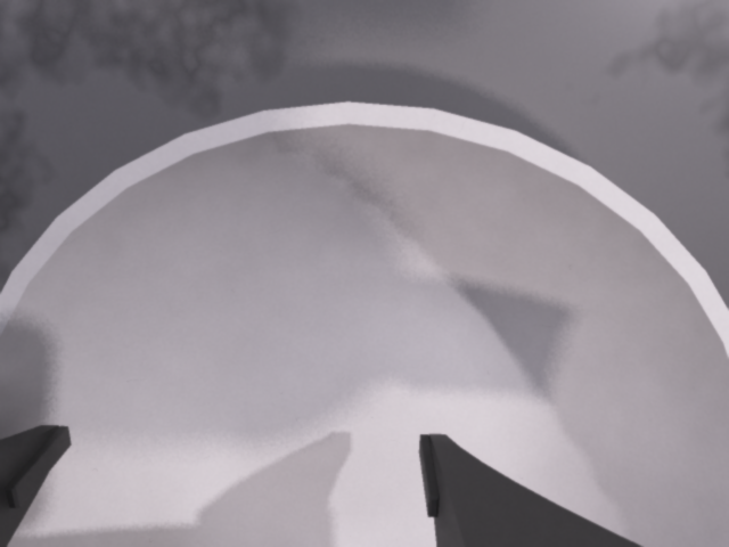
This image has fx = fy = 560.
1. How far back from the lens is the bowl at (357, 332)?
The depth is 127 mm.
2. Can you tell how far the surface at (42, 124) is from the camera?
That's 121 mm.
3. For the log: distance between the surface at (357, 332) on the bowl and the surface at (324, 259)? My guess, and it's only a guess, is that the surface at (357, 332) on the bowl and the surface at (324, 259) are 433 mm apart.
Close to 19 mm.
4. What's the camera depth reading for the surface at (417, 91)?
I'd say 116 mm.
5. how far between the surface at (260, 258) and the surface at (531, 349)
Looks like 63 mm.
